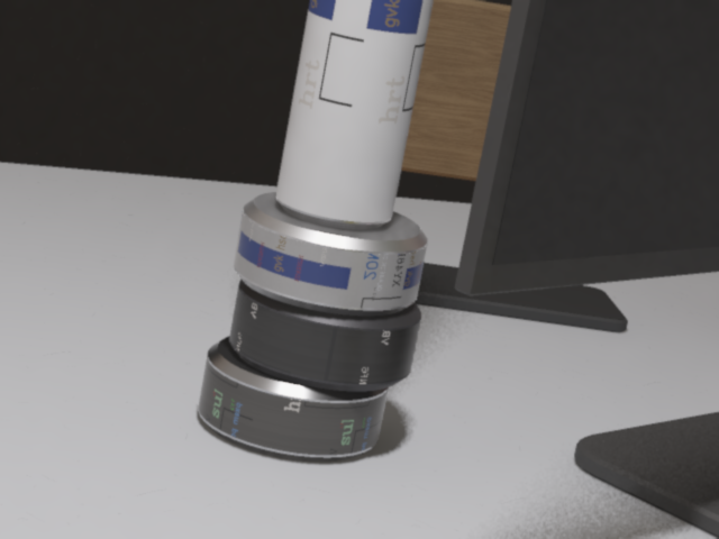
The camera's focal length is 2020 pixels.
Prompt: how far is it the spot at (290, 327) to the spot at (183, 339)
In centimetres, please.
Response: approx. 16.8 centimeters

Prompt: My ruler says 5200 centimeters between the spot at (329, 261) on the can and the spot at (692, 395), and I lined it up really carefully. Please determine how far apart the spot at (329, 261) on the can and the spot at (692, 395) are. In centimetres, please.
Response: It looks closer to 31.6 centimeters, so I'd double-check that 5200 centimeters.

